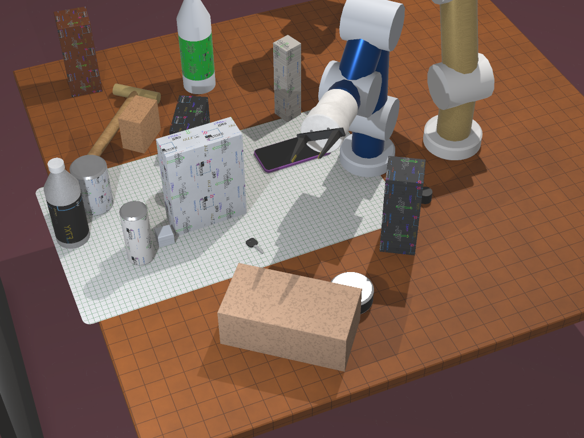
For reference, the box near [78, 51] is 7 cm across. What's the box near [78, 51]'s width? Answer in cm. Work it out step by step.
Real size = 7.0 cm, as given
No estimate is needed, so the answer is 7.0 cm.
